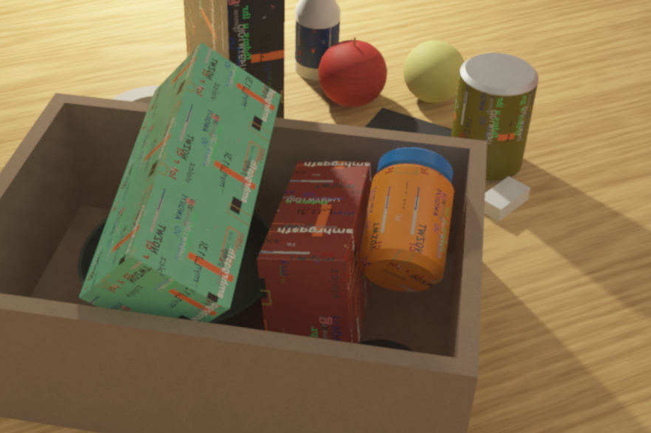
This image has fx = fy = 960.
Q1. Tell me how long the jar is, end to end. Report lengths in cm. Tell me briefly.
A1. Around 11 cm long.

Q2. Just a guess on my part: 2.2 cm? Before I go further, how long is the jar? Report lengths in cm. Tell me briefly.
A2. Approximately 11 cm.

